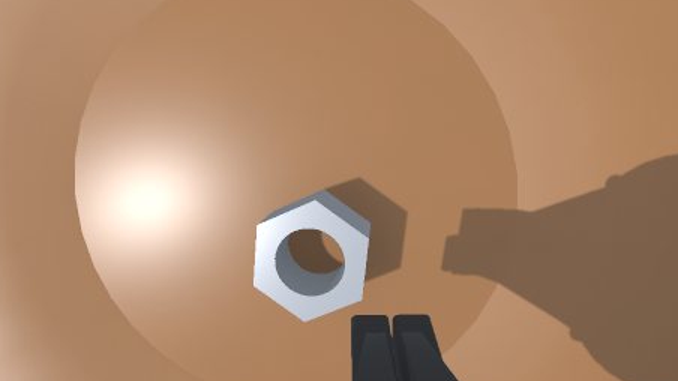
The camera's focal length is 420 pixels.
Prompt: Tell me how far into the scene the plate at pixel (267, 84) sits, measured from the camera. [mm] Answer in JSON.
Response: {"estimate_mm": 129}

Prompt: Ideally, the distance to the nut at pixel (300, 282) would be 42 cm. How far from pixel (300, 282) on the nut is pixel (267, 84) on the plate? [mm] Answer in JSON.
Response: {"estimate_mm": 62}

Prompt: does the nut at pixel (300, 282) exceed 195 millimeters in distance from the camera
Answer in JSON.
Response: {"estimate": false}

